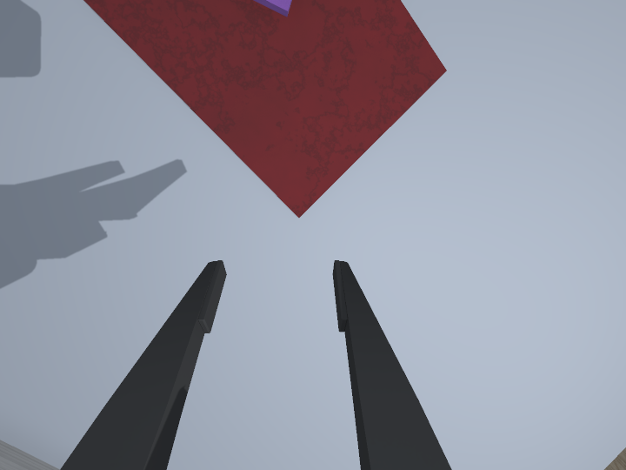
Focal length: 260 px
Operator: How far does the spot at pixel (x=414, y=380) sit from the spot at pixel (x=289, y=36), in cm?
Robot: 46.8cm
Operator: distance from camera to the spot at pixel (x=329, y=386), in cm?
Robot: 35.9cm
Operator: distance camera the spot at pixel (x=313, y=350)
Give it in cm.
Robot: 34.5cm
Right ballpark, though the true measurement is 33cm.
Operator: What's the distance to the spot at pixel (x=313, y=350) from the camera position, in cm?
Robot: 33cm
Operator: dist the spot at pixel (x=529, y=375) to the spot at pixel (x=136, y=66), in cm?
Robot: 64.4cm
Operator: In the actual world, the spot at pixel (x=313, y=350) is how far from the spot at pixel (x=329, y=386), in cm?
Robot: 5.9cm
